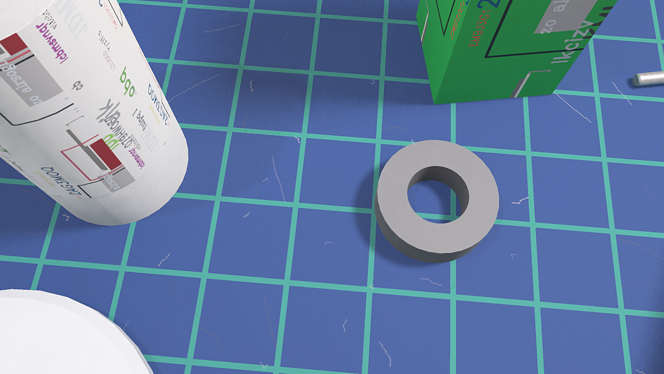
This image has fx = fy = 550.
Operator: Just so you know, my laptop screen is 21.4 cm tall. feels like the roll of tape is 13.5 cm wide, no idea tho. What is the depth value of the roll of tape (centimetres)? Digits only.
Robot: 29.4
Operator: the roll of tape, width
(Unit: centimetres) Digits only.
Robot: 6.2
